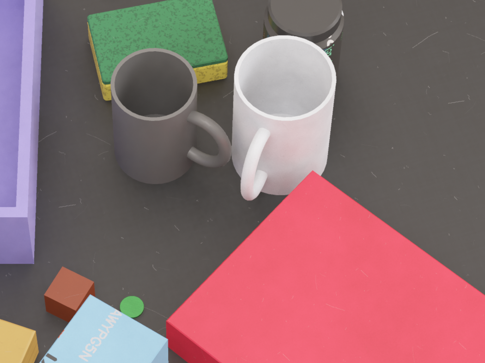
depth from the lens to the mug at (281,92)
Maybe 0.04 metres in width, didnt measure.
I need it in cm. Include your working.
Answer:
Real span ~ 7.6 cm
Opposite edges: (232, 116), (331, 120)
Span in pixels = sqrt((331 - 232)**2 + (120 - 116)**2) = 99 px
Focal length ~ 2060 px
Depth = focal length * real span / span in pixels = 2060 * 7.6 / 99 = 158.1 cm
